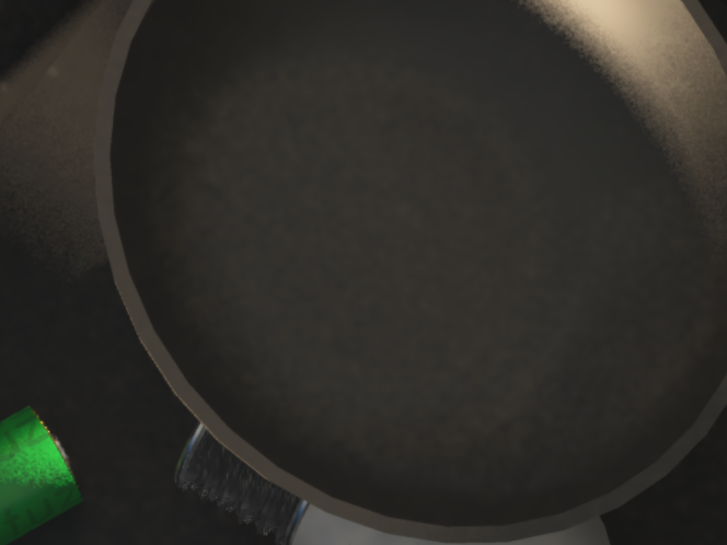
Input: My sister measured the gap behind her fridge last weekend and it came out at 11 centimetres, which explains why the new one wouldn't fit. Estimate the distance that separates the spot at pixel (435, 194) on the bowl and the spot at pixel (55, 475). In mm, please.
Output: Approximately 90 mm
